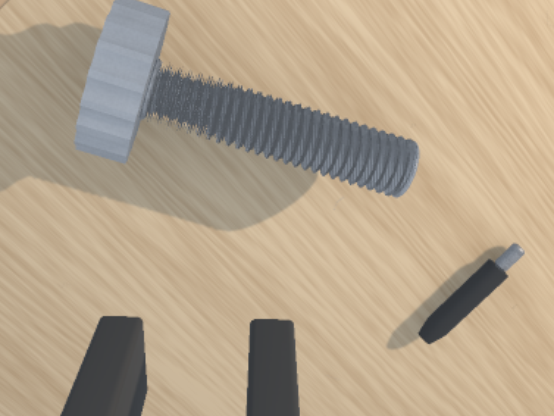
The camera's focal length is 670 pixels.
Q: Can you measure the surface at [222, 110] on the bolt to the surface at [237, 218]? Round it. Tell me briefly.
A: Looks like 6 centimetres.
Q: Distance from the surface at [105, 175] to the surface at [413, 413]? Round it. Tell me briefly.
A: It comes to 16 centimetres.
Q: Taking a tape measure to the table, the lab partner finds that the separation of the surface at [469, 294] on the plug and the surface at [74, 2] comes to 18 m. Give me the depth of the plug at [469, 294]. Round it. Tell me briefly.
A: Roughly 26 centimetres from the viewpoint.
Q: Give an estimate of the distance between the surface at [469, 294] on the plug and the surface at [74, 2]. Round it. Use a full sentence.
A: It looks closer to 18 centimetres, so I'd double-check that 18 m.
